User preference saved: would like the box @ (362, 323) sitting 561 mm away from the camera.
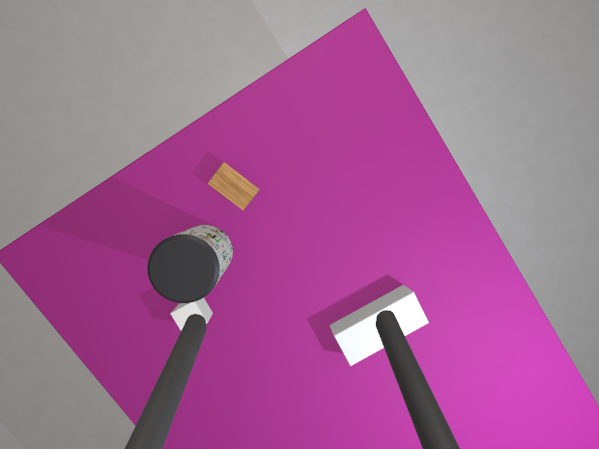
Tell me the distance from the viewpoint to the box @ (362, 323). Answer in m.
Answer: 0.418 m
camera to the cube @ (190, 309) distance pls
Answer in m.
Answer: 0.397 m
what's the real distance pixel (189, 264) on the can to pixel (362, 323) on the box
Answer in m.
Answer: 0.243 m
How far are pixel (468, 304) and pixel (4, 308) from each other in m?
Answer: 1.486 m
